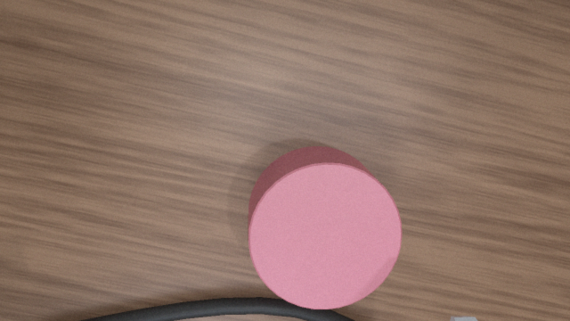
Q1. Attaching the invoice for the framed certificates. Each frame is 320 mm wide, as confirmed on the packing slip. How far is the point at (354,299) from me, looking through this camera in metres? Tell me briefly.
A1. The point at (354,299) sits about 0.148 meters away.

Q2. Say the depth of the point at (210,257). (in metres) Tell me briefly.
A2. 0.169 meters, roughly.

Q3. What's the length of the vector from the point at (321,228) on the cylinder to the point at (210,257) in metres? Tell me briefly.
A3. Roughly 0.044 meters in a straight line.

